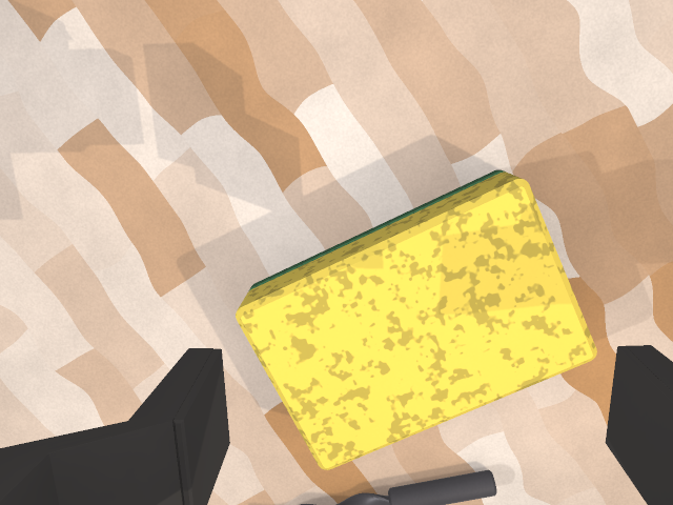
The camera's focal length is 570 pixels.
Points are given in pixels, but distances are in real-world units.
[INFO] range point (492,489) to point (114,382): 138 mm
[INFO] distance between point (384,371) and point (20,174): 132 mm
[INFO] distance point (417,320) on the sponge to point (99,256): 108 mm
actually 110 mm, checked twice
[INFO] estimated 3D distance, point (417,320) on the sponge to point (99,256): 110 mm
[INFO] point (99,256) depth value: 195 mm
